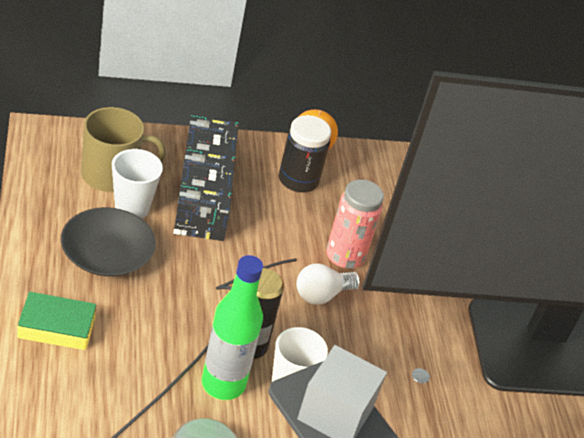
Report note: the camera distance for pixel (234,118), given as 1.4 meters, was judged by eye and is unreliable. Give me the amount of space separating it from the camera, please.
3.21 meters.
